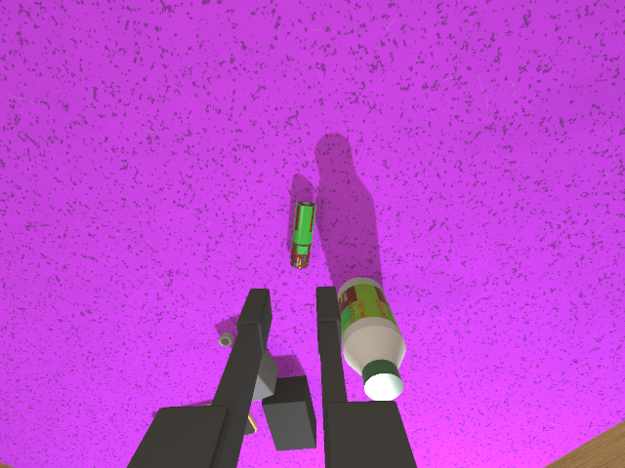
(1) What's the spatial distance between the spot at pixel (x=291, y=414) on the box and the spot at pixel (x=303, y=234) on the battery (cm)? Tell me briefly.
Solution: The distance is about 24.6 cm.
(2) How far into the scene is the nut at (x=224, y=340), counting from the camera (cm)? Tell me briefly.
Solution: I'd say 33.5 cm.
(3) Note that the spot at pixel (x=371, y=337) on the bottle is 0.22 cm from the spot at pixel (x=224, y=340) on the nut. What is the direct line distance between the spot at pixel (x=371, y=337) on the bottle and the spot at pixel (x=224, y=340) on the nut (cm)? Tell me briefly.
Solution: Roughly 21.1 cm. The 0.22 cm figure must have the wrong number or unit.
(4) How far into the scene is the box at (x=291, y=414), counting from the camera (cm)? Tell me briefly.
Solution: The camera is 33.1 cm from the box at (x=291, y=414).
